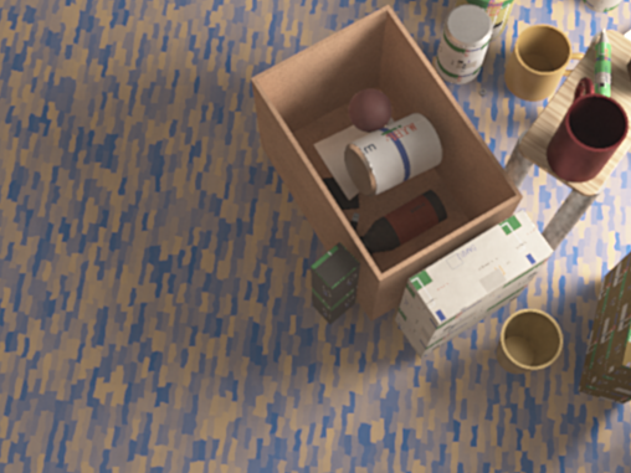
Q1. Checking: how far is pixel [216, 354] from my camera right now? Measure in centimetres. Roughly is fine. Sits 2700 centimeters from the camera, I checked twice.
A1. I think there's been a mix-up: it looks like 133 centimeters, not 2700 centimeters.

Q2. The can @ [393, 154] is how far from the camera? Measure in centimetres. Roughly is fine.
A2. around 123 centimeters

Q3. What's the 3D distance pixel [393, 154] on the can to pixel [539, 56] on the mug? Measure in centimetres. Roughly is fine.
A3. around 36 centimeters

